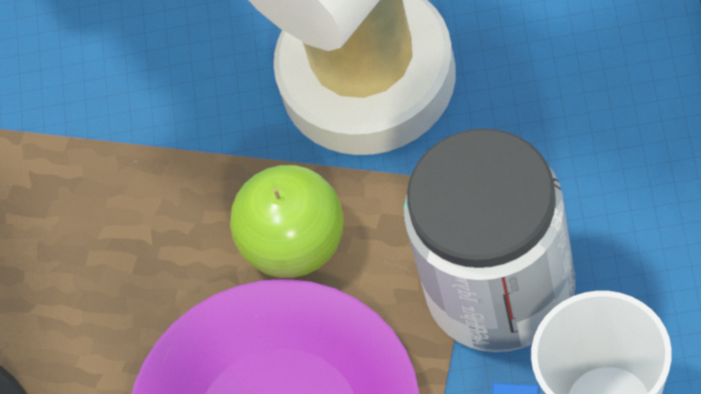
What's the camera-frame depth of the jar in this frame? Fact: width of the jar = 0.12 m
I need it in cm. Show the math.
Actual span = 12.0 cm (given)
Edge pixels: (415, 259), (566, 221)
Apparent span = sqrt((566 - 415)**2 + (259 - 221)**2) = 156 px
Focal length ~ 2570 px
Depth = focal length * actual span / apparent span = 2570 * 12.0 / 156 = 197.7 cm
